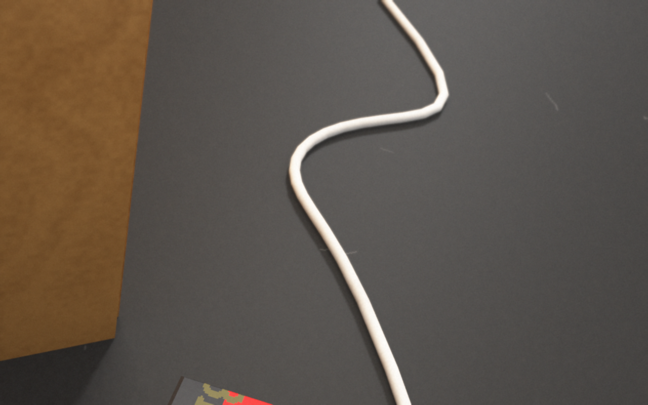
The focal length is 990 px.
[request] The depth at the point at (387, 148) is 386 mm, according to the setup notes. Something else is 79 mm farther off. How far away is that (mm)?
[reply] 465 mm
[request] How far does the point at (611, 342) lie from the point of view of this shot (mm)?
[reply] 323 mm
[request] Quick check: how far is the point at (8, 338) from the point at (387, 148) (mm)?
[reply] 174 mm
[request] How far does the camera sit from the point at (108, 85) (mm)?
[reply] 226 mm
